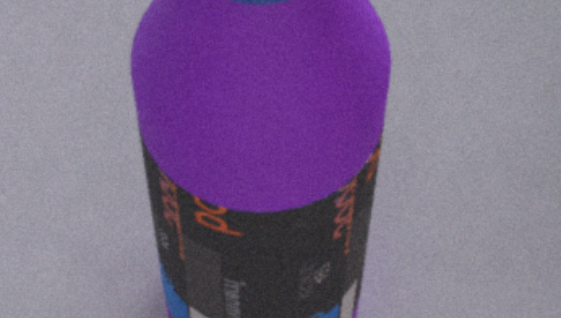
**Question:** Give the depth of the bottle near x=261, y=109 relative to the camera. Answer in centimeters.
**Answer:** 26.7

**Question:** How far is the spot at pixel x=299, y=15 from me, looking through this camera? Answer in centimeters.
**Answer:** 25.6

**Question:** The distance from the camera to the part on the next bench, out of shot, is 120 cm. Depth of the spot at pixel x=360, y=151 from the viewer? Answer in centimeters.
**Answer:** 28.8

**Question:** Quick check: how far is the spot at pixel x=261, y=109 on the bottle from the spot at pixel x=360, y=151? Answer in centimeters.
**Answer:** 3

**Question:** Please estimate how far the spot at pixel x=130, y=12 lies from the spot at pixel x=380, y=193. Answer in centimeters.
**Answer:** 9.9

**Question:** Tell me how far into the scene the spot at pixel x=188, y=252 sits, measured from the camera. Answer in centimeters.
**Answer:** 32

